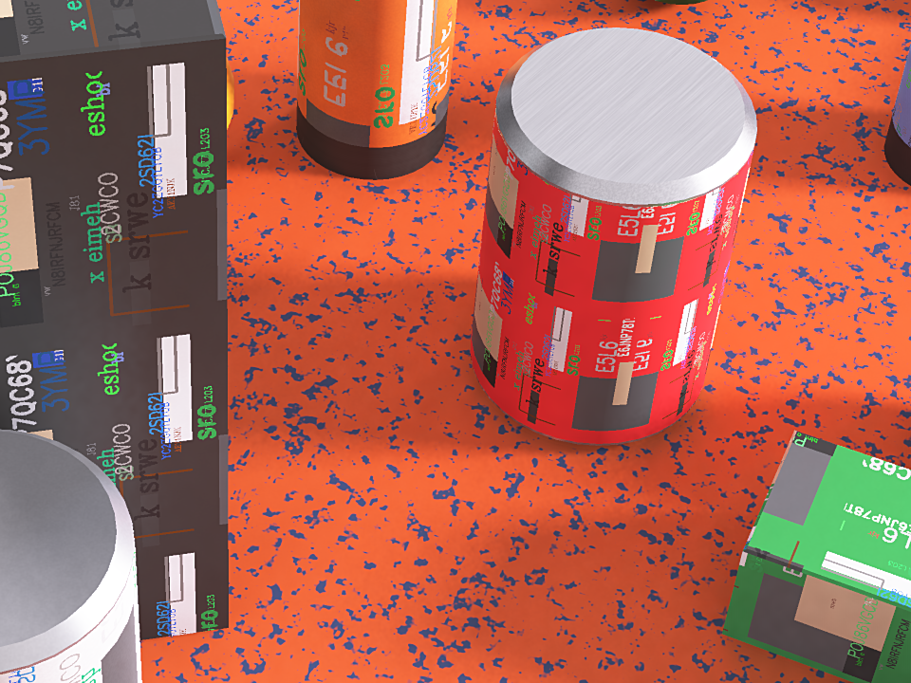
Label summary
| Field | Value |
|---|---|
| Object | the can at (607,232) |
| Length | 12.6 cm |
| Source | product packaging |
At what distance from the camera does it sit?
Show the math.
Physical size ≈ 12.6 cm (from the question)
Edge pixels: (557, 440), (644, 30)
Size in the image = √((644 - 557)² + (440 - 30)²) = 419 px
Focal length ≈ 2420 px
Distance from the camera = focal length · physical size / size in the image = 2420 · 12.6 / 419 = 72.8 cm
